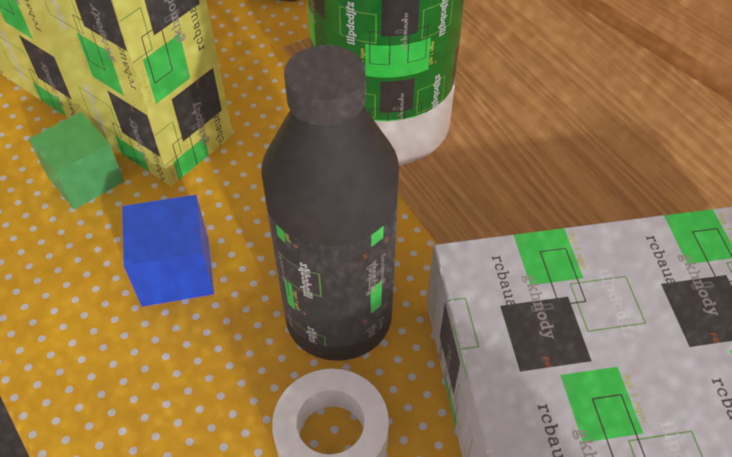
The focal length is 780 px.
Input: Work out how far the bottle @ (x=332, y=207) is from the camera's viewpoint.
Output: 0.309 m
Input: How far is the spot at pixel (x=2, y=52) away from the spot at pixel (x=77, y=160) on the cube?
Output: 0.122 m
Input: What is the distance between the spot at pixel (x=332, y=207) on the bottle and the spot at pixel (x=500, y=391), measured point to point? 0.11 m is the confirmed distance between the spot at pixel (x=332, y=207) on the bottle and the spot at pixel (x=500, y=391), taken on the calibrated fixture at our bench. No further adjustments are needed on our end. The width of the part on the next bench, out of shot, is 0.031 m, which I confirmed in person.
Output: 0.11 m
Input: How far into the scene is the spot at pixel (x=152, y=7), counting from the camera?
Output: 0.4 m
